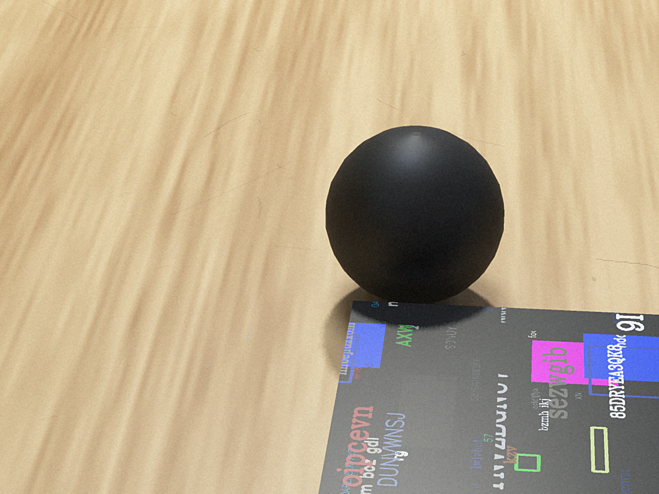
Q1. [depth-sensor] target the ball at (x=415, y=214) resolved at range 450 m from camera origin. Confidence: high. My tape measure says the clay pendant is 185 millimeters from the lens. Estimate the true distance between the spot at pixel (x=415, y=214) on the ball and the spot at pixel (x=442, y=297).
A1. 25 millimeters

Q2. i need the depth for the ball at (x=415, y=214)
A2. I think there's been a mix-up: it looks like 453 millimeters, not 450 m.

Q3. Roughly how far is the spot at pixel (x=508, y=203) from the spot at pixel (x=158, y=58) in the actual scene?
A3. 141 millimeters

